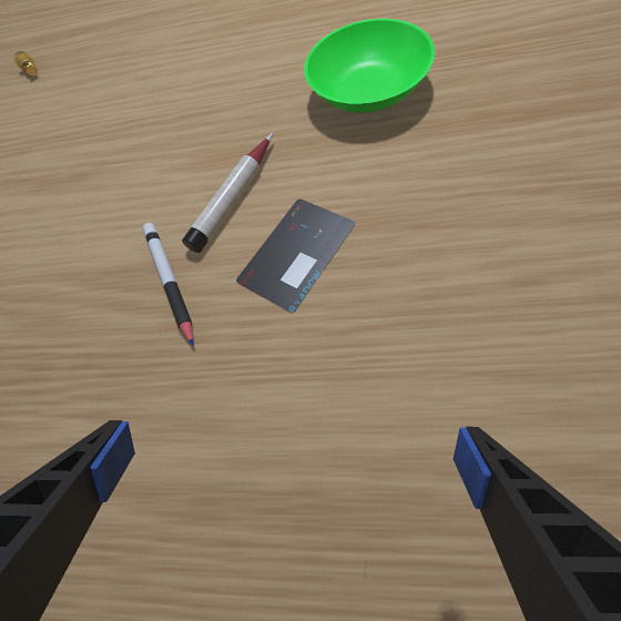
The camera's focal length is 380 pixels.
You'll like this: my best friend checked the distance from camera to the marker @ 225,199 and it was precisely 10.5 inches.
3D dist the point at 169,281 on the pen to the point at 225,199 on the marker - 2.8 inches.
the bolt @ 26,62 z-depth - 15.5 inches.
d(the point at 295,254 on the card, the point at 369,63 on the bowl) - 7.4 inches.
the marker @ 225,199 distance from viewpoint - 10.5 inches.
